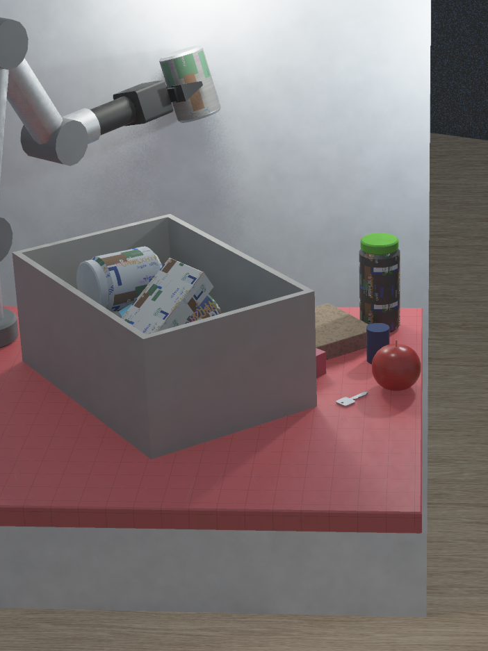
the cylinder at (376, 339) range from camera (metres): 2.49
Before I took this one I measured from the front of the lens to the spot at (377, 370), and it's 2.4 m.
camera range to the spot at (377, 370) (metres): 2.4
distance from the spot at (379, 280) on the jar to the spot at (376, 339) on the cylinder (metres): 0.11
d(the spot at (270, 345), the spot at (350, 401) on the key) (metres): 0.16
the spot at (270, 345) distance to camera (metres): 2.31
